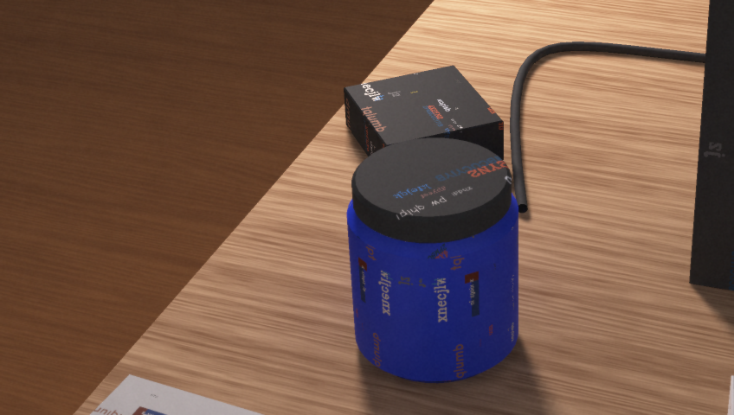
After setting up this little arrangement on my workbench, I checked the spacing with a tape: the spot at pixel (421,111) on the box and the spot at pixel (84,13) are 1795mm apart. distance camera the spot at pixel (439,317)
582mm.
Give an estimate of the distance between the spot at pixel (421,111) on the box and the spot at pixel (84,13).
That's given as 1795mm.
